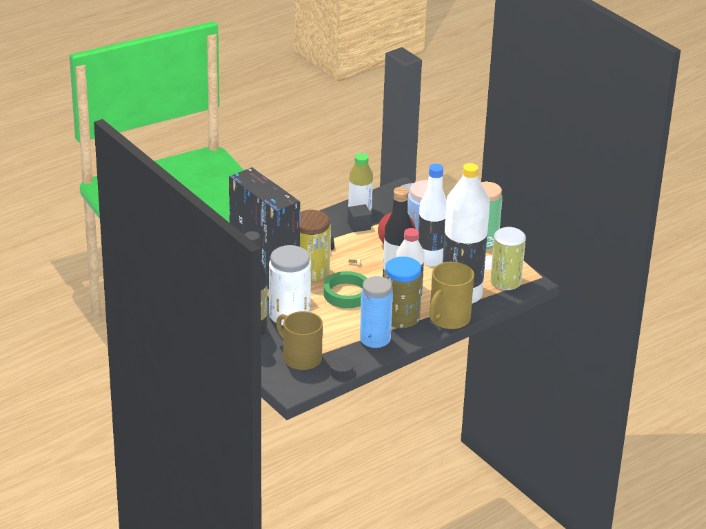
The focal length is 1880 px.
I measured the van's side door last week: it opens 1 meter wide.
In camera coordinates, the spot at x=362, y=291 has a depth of 3.7 meters.
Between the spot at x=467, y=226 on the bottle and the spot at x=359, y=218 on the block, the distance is 0.4 meters.
